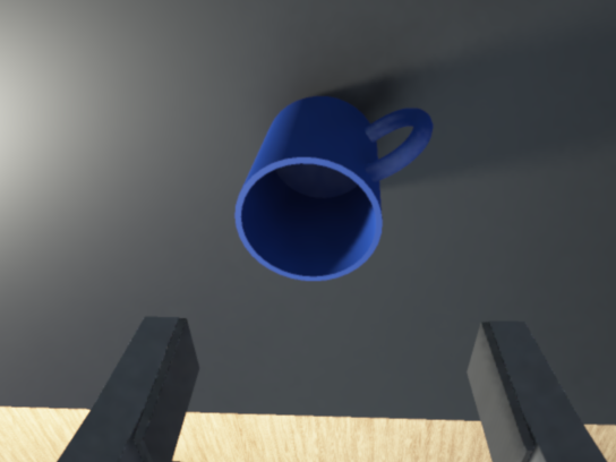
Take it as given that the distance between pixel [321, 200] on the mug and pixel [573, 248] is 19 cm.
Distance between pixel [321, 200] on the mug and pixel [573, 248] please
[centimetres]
19 cm
